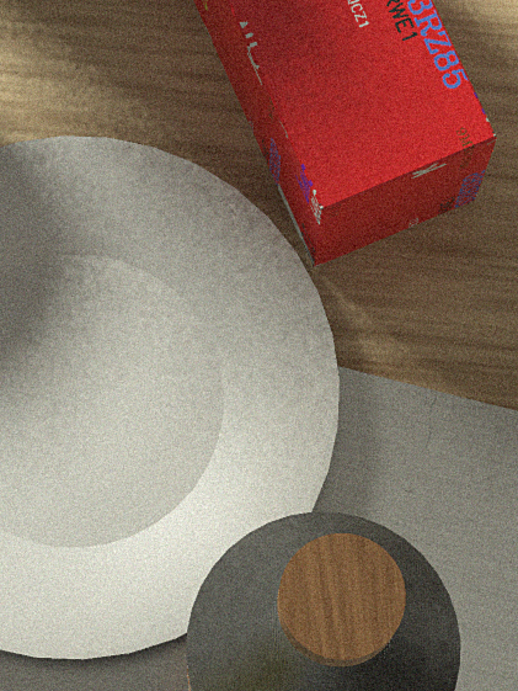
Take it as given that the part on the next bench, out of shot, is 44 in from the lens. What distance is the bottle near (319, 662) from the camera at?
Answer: 26.3 in
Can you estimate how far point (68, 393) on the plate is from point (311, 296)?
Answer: 3.6 in
